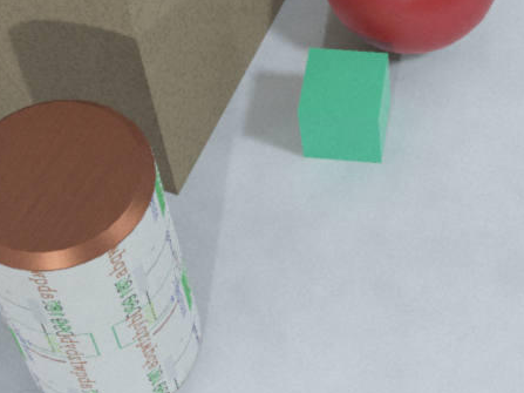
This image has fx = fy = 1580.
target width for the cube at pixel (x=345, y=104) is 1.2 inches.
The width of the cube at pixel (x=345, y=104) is 1.4 inches.
